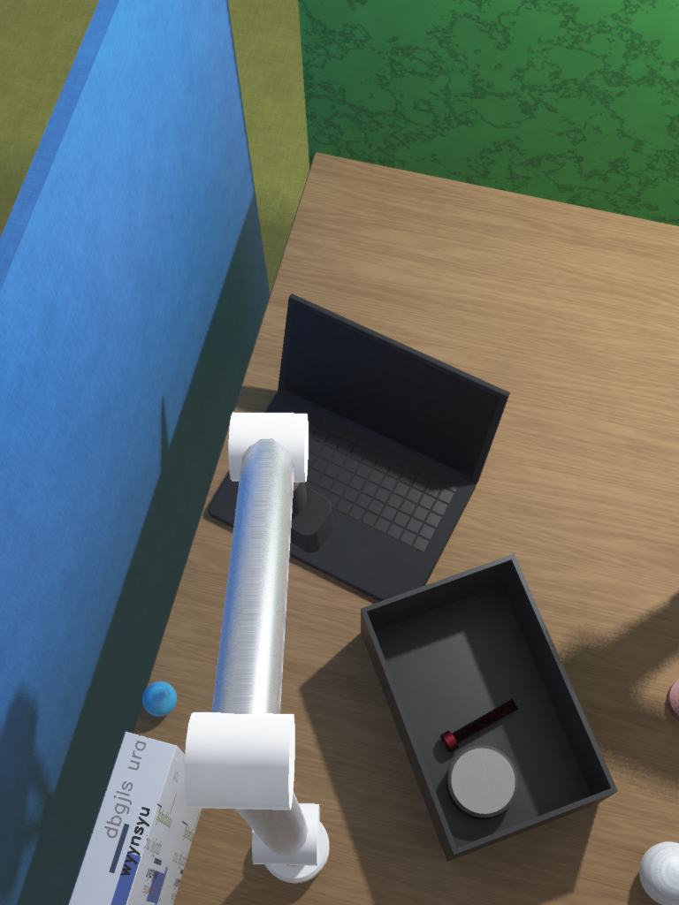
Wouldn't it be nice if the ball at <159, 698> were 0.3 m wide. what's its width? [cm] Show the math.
Depth ≈ 151.8 cm
Edge pixels: (147, 711), (171, 686)
Size in the image = √((171 - 147)² + (711 - 686)²) = 35 px
Focal length ≈ 1220 px
True size = depth · size in the image / focal length = 151.8 · 35 / 1220 = 4.4 cm
